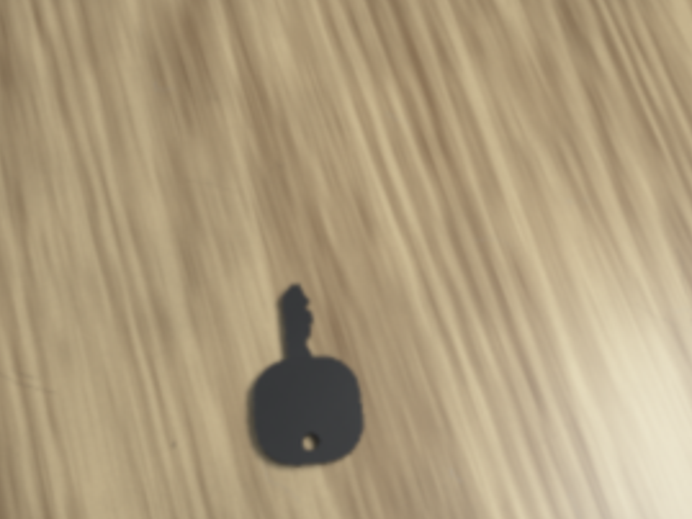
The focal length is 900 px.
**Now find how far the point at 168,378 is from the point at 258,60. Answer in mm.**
92 millimeters

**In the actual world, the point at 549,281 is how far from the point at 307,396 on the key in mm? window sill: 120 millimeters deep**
68 millimeters

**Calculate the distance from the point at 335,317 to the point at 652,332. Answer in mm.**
78 millimeters

